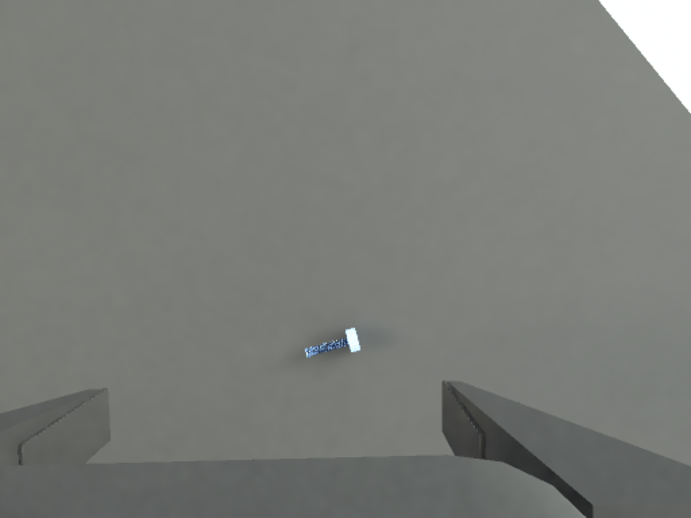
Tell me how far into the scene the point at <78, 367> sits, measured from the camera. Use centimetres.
17.4 cm.

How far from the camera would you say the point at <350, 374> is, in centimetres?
18.1 cm, roughly.

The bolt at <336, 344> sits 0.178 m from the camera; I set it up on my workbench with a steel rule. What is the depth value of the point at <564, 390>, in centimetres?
19.2 cm from the camera.

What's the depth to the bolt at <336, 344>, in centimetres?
Depth: 17.8 cm.

